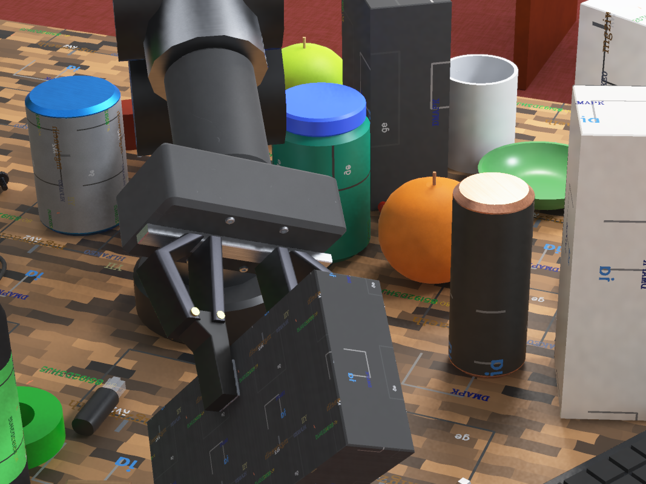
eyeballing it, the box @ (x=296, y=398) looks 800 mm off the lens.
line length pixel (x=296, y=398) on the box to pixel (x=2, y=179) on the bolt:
625 mm.
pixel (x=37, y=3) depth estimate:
3655 mm.
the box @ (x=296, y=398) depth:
722 mm.
